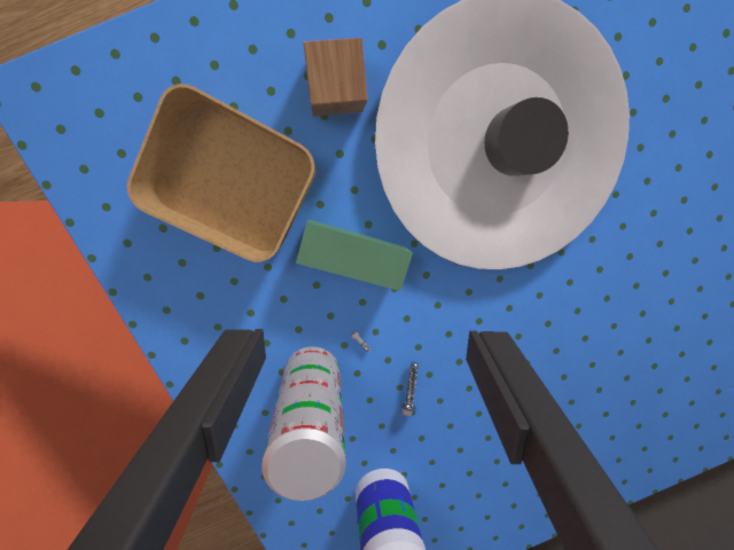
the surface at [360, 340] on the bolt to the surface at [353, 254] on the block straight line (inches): 3.7
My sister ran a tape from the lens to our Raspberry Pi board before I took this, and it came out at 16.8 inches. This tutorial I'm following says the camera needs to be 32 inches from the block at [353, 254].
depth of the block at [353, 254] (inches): 12
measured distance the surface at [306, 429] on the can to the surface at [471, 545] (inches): 13.4
